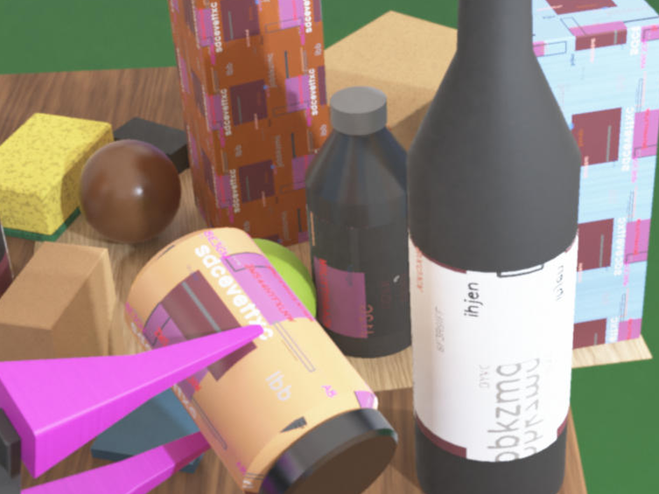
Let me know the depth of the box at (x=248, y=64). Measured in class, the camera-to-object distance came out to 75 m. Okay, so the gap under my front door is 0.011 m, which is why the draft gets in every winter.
It looks closer to 0.811 m, so I'd double-check that 75 m.

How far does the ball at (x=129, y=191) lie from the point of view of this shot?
Approx. 0.86 m.

